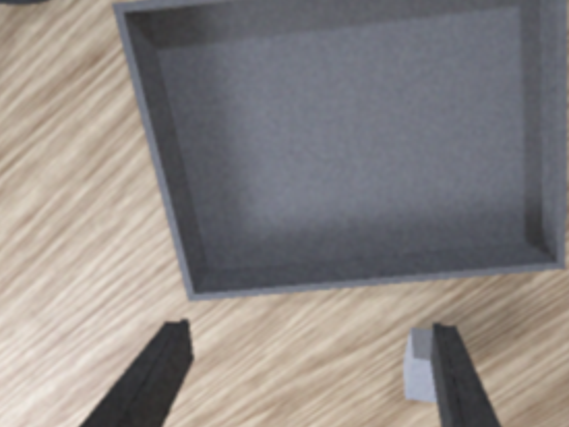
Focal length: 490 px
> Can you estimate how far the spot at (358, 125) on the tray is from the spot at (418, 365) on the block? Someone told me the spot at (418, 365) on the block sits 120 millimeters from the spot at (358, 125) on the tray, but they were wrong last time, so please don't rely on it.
Around 187 millimeters.
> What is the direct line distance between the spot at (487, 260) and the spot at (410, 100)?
They're about 129 millimeters apart.
